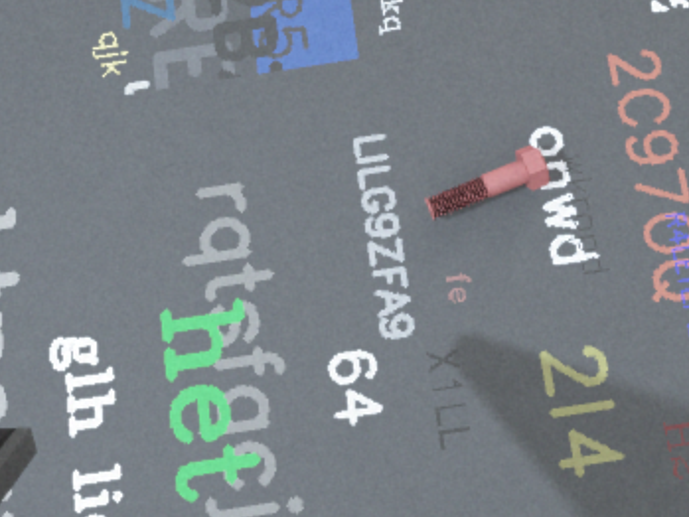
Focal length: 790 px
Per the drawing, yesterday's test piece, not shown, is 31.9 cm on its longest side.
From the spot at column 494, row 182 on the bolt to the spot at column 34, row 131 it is 11.8 cm.
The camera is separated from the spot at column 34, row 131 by 21.3 cm.
